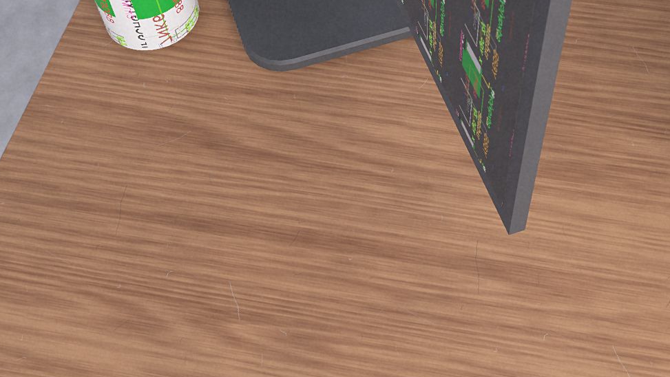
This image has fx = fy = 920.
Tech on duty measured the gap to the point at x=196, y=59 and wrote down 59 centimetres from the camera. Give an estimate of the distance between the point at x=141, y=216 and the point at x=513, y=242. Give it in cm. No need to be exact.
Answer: It comes to 21 centimetres.
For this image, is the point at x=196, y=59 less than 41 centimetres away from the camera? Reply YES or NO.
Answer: NO
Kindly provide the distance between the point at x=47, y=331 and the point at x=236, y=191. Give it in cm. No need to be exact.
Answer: Straight line: 13 centimetres.
